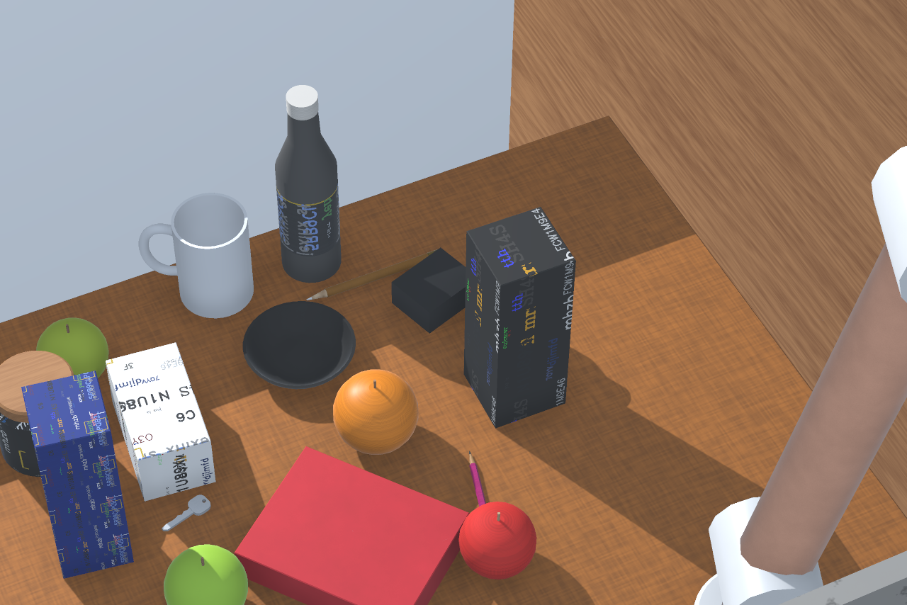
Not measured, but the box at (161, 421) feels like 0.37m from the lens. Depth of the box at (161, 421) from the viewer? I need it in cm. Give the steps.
Real size ≈ 7.3 cm
Edges: (122, 433), (199, 408)
Size in pixels = √((199 - 122)² + (433 - 408)²) = 81 px
Focal length ≈ 2270 px
Depth = focal length · real size / size in pixels = 2270 · 7.3 / 81 = 204.6 cm
